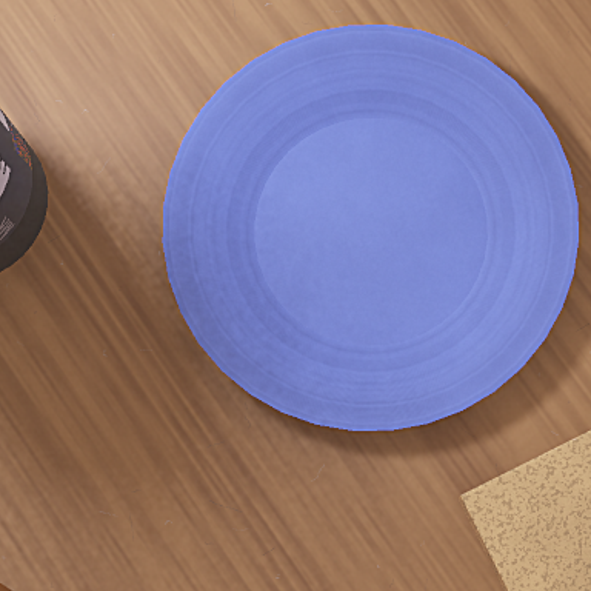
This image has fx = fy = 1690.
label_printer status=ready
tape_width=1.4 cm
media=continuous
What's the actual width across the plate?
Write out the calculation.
Distance ≈ 85.7 cm
Opposite edges: (163, 227), (577, 227)
Apparent size = 577 - 163 = 414 px
Actual size = distance * apparent size / focal length = 85.7 * 414 / 1690 = 21.0 cm
